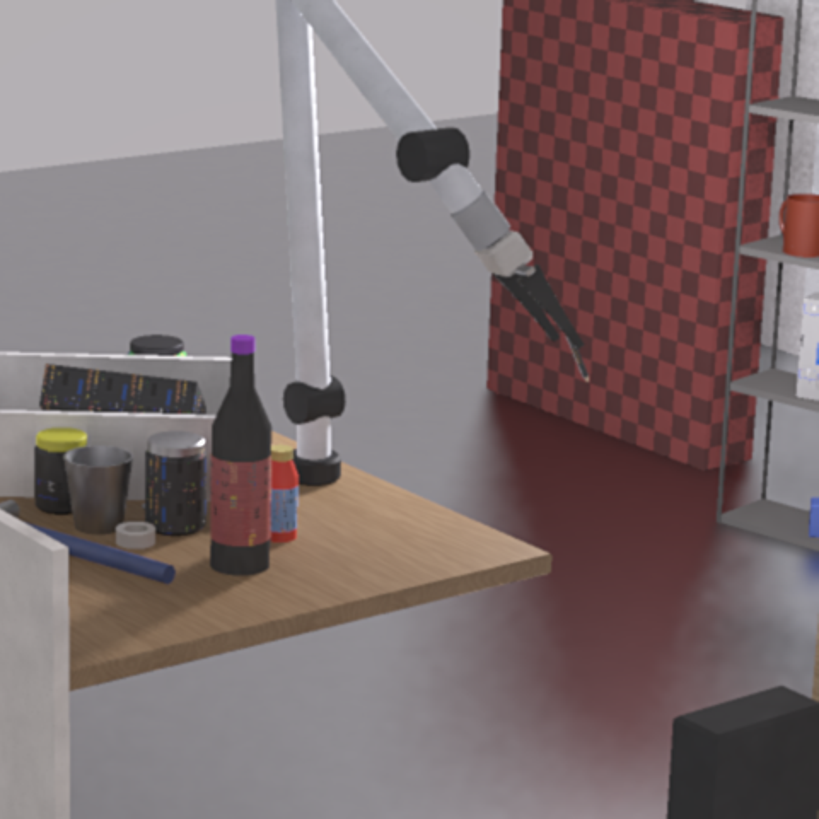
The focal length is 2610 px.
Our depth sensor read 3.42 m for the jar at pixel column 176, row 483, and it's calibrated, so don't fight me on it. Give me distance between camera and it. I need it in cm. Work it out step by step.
Distance from the camera ≈ 342.0 cm (your figure)
No estimate is needed, so the answer is 342.0 cm.
